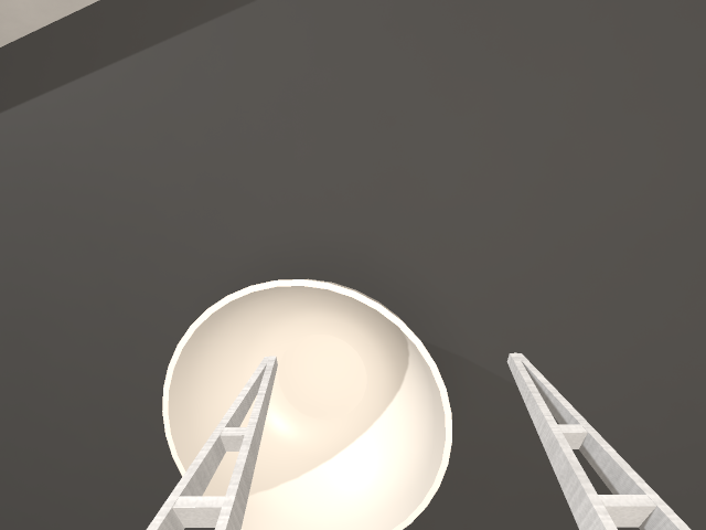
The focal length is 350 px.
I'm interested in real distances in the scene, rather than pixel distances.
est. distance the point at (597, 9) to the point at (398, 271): 17 centimetres
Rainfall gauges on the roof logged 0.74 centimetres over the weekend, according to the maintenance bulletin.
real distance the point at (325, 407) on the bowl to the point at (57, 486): 21 centimetres
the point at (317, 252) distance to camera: 21 centimetres
